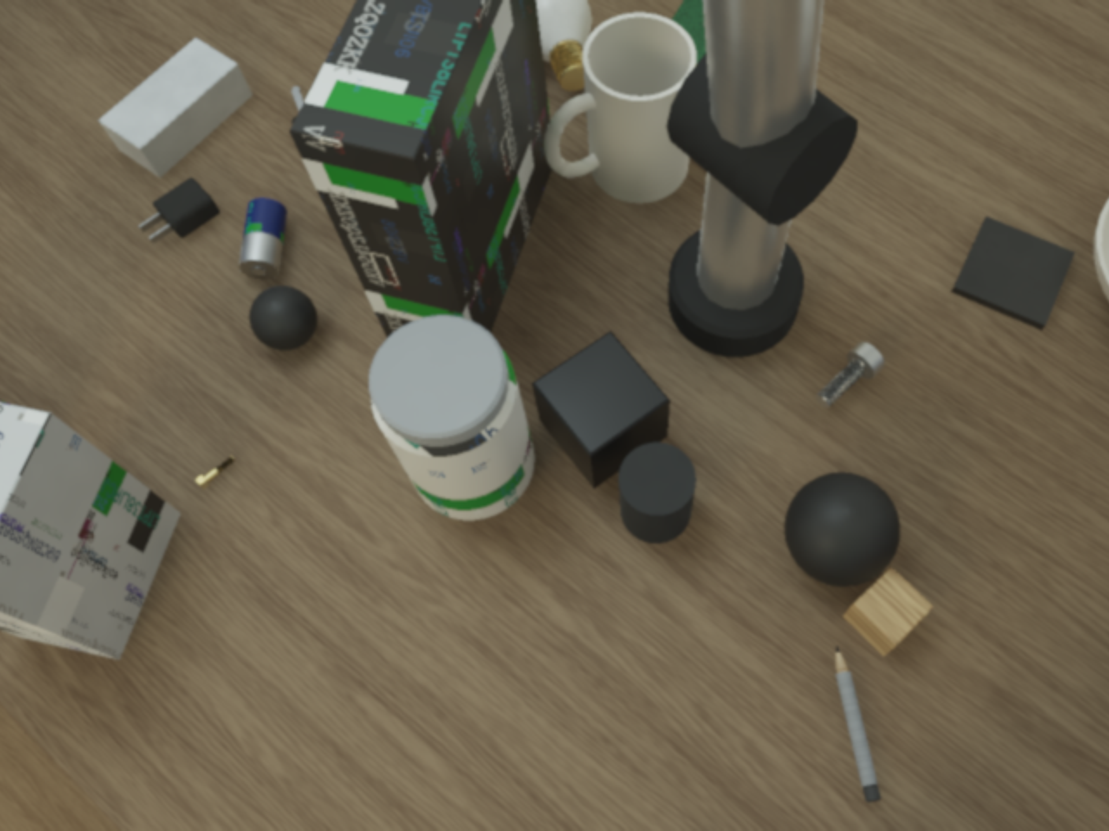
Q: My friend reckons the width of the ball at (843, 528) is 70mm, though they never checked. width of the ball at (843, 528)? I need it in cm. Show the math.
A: Depth ~ 57.8 cm
Endpoints: (784, 529), (900, 529)
Size in pixels = 900 - 784 = 116 px
Focal length ~ 1020 px
Real size = depth * size in pixels / focal length = 57.8 * 116 / 1020 = 6.6 cm
